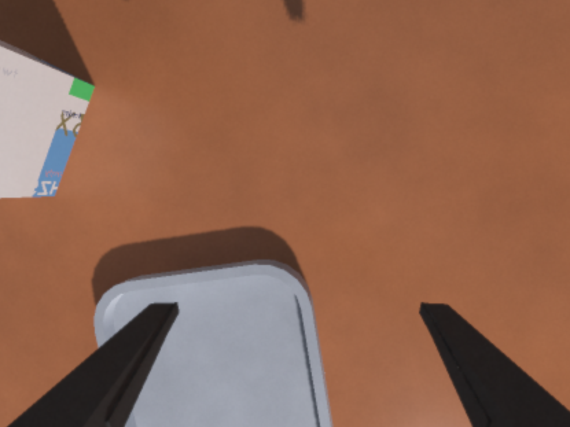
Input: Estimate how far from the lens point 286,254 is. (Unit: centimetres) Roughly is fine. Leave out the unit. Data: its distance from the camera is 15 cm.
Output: 15
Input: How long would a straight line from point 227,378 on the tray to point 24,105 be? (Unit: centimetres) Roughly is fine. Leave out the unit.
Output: 15
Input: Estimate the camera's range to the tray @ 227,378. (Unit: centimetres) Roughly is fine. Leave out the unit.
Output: 16
